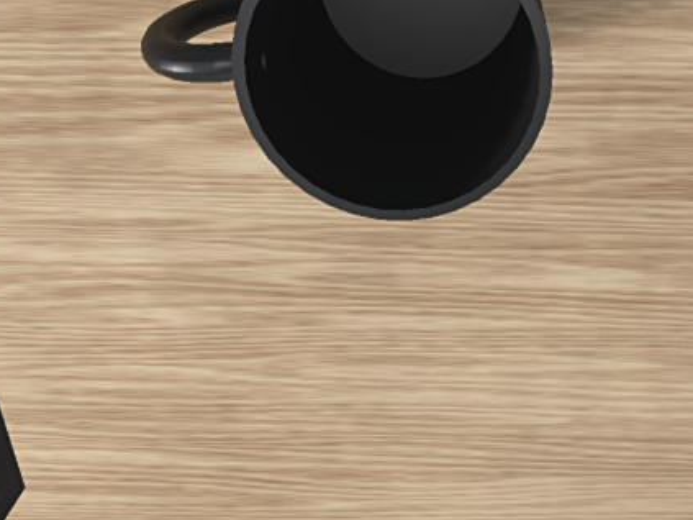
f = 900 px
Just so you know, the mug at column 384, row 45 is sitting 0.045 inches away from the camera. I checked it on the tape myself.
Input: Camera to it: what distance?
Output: About 12.4 inches, going by the photo. Is 0.045 inches a typo?
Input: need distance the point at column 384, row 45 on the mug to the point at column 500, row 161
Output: 4.3 inches
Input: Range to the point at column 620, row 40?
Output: 12 inches
